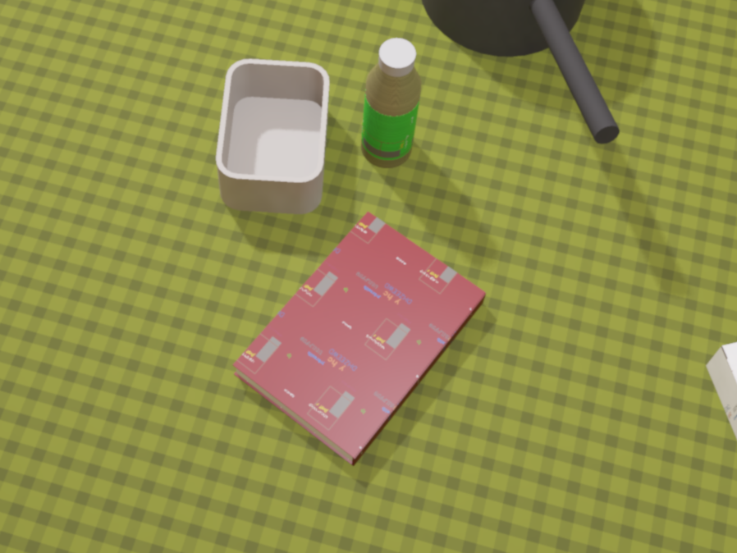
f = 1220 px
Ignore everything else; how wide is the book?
5.1 inches

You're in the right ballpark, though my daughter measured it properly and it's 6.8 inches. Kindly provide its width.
6.8 inches

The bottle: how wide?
2.4 inches

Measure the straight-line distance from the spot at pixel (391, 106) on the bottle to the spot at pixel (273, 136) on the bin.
7.7 inches

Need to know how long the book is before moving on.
9.8 inches

